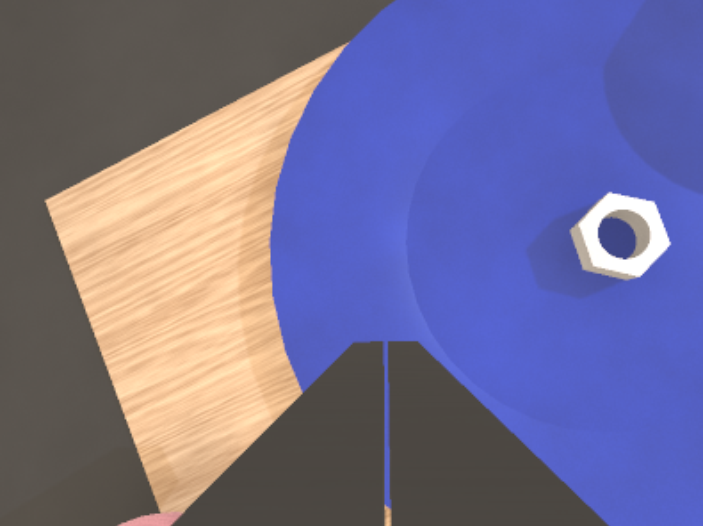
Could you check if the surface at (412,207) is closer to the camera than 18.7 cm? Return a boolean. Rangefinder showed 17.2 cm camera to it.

true

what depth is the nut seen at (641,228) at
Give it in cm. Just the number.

15.4

